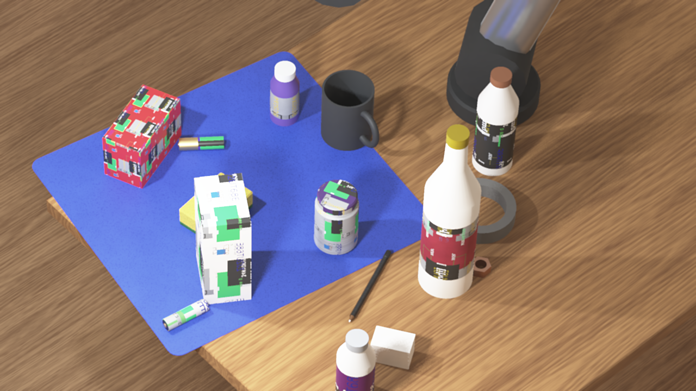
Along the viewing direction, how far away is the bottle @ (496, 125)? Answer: Approx. 11.9 feet
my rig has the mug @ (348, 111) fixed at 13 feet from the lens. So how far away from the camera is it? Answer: 13 feet
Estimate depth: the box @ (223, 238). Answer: Approx. 12.2 feet
